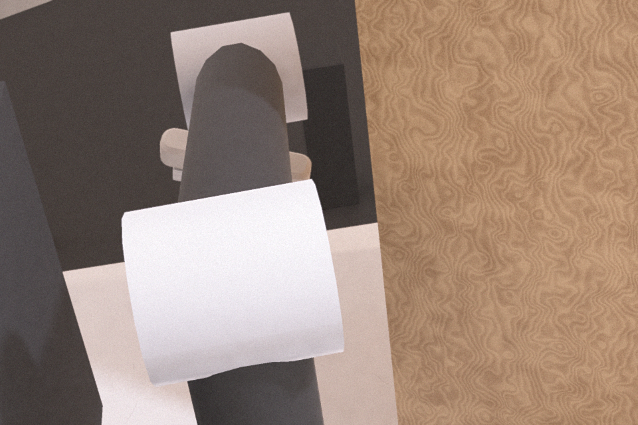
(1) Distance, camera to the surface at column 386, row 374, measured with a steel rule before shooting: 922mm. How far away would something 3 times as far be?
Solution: 2766mm.
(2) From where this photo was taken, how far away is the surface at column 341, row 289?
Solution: Approx. 1013mm.
